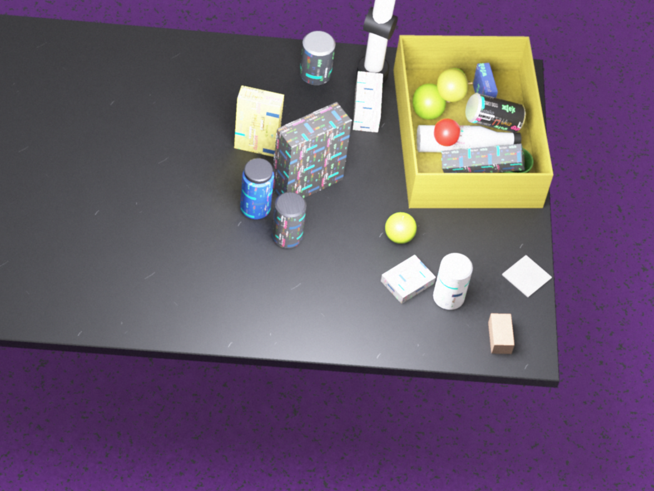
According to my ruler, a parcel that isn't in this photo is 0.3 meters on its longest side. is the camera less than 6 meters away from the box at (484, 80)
yes
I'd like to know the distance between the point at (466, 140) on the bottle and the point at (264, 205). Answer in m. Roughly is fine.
Looks like 0.5 meters.
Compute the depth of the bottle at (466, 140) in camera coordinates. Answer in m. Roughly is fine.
3.8 meters or so.
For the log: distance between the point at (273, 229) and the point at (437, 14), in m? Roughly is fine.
Around 1.6 meters.
